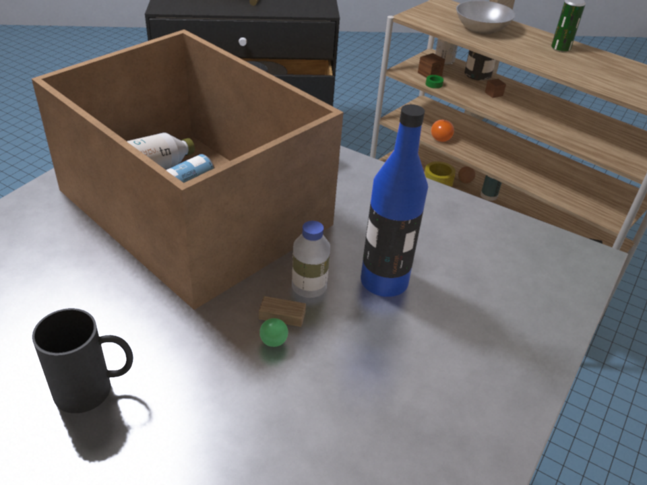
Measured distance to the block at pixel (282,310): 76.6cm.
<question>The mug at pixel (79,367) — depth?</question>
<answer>approx. 62.1cm</answer>
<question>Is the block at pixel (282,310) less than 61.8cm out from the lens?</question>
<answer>no</answer>
